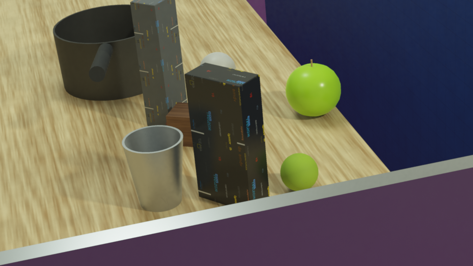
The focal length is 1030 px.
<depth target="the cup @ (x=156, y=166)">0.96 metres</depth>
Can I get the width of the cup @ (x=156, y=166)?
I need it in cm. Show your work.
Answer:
Depth = 96.0 cm (given)
Opposite edges: (129, 168), (182, 168)
Apparent span = 182 − 129 = 53 px
True span = depth × apparent span / focal length = 96.0 × 53 / 1030 = 4.9 cm
